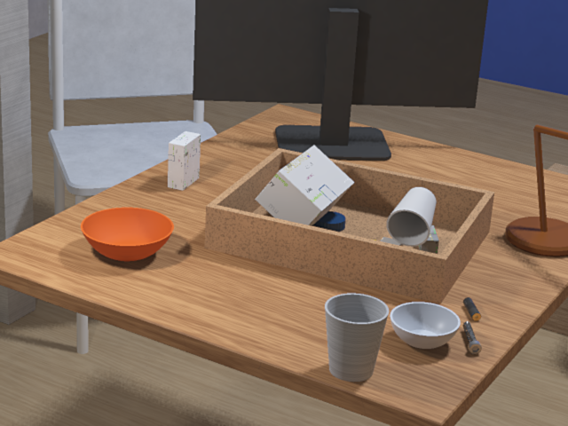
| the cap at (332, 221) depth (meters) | 2.2 |
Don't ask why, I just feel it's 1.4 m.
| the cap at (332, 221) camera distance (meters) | 2.2 |
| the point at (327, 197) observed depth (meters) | 2.1 |
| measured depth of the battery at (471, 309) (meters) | 1.9 |
